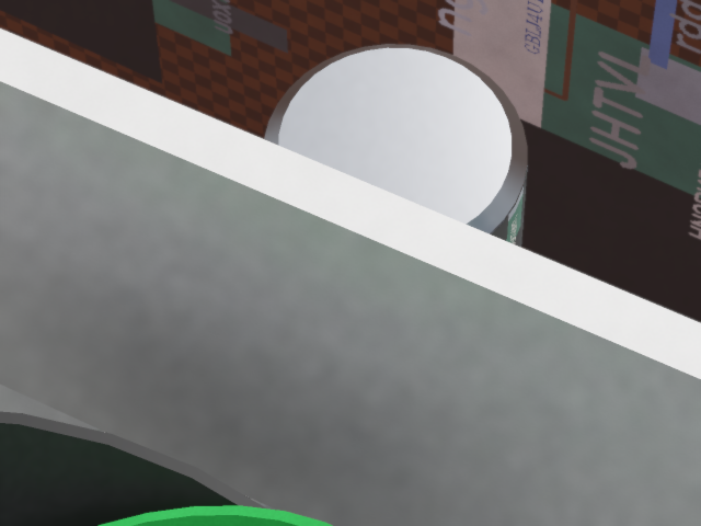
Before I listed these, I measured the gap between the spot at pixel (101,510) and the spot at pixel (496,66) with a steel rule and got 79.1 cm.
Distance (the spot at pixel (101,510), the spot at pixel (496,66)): 79.1 cm.
